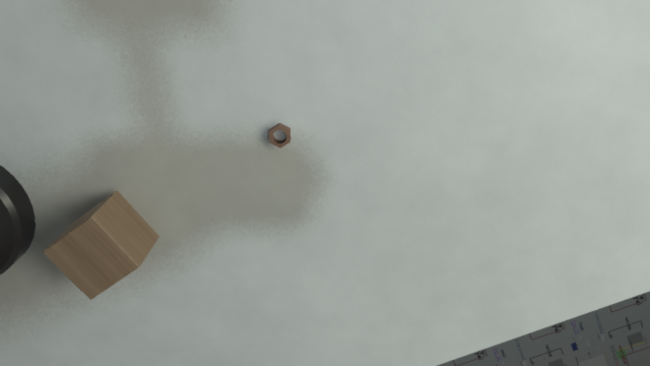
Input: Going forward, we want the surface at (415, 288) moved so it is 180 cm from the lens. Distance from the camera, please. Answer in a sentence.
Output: The depth is 38.4 cm.
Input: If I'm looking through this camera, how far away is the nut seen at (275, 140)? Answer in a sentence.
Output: It's roughly 34.1 cm from the lens.
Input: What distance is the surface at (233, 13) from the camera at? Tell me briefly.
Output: 31.7 cm, roughly.
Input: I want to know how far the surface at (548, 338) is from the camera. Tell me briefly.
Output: 117.9 cm or so.
